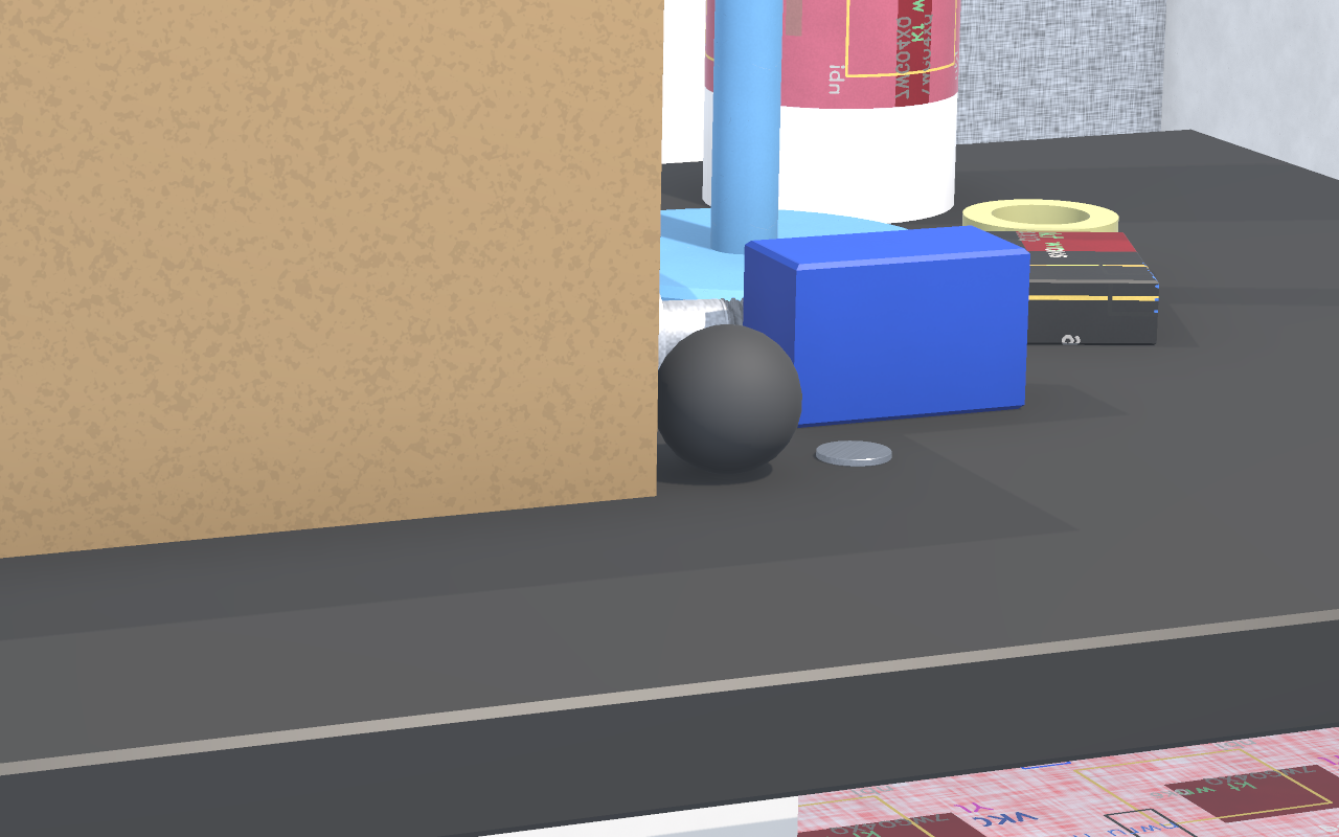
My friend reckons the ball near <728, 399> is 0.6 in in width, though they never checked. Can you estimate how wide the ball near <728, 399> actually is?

1.5 in.

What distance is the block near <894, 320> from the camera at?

47.8 in.

